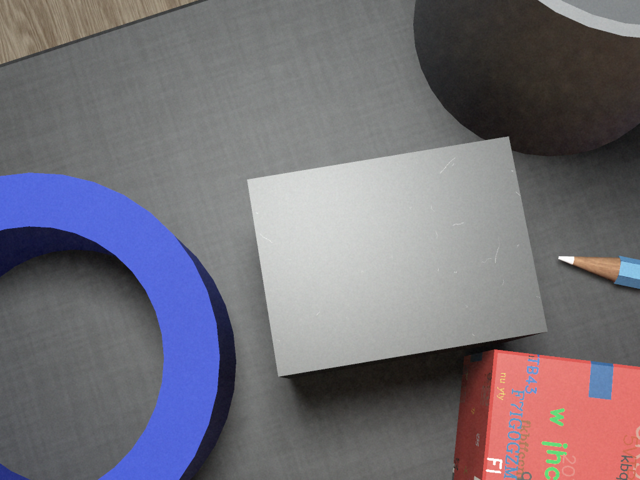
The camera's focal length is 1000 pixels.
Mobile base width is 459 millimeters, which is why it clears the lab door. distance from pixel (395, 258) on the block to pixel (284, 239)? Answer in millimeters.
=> 30
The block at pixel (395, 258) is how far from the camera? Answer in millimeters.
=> 261
